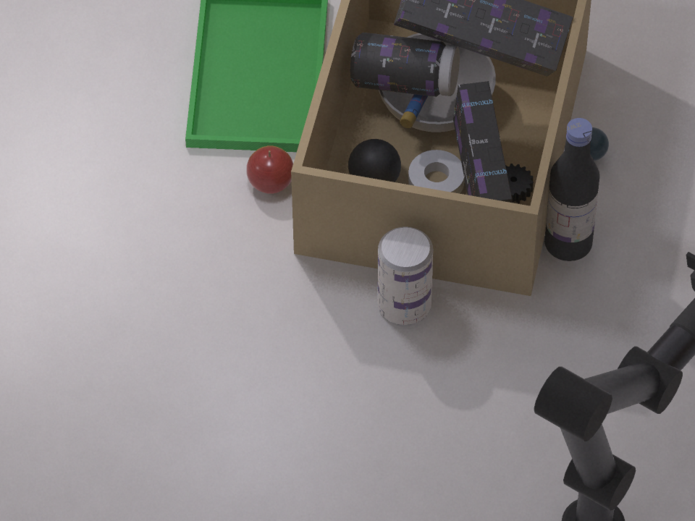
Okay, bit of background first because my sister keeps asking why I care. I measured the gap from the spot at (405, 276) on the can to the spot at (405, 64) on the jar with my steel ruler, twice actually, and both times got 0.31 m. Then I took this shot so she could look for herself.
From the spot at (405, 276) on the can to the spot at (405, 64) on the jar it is 0.31 m.
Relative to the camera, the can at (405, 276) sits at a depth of 3.48 m.
